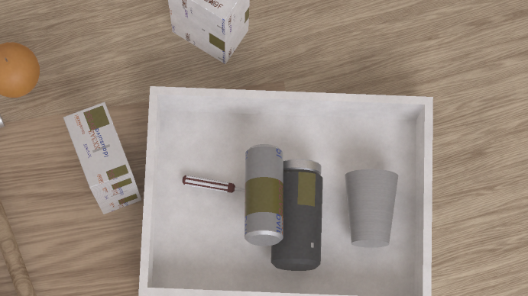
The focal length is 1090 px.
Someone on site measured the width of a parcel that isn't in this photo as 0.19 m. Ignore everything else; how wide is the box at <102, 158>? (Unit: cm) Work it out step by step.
Depth ≈ 143.4 cm
Edges: (82, 166), (123, 150)
Size in the image = √((123 − 82)² + (166 − 150)²) = 44 px
Actual size = depth × size in the image ÷ focal length = 143.4 × 44 ÷ 1090 = 5.8 cm
